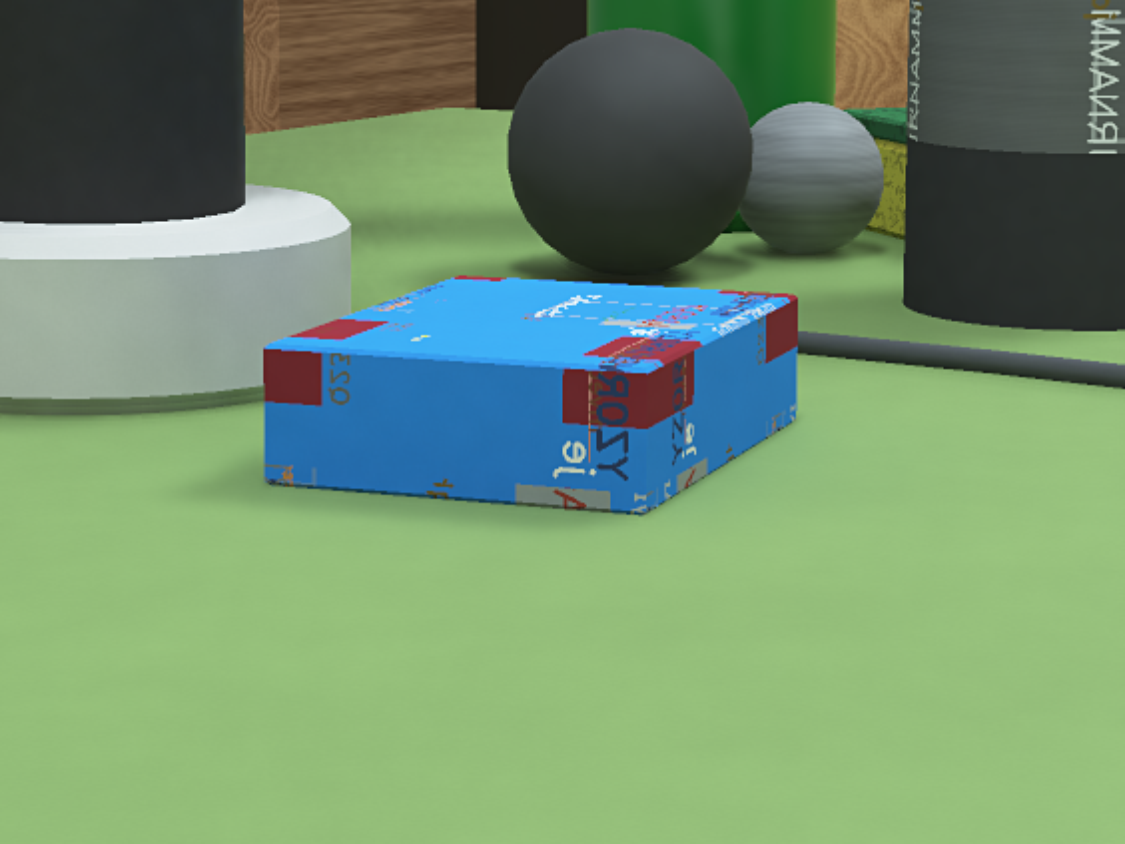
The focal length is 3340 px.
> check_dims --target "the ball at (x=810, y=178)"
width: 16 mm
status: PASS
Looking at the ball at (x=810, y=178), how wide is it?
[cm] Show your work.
Physical size ≈ 1.6 cm (your figure)
There's nothing to calculate: the width is 1.6 cm.
